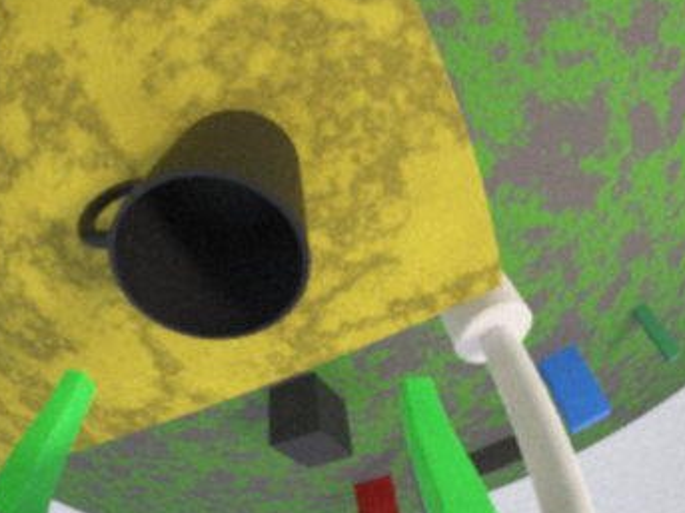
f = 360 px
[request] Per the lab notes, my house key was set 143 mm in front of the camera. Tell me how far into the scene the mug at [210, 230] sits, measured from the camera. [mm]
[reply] Roughly 240 millimetres.
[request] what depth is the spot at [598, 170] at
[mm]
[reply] Roughly 1020 millimetres.
